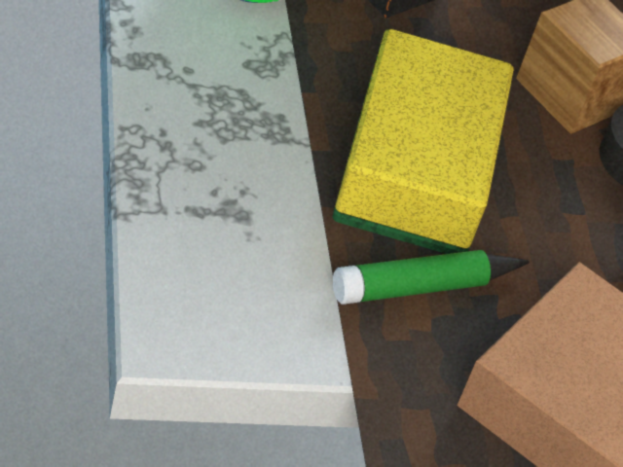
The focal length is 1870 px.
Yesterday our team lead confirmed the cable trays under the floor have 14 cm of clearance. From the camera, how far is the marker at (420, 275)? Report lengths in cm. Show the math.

Physical size ≈ 1.6 cm
Opposite edges: (428, 255), (433, 291)
Size in the image = sqrt((433 - 428)^2 + (291 - 255)^2) = 36 px
Depth = focal length * physical size / size in the image = 1870 * 1.6 / 36 = 83.1 cm
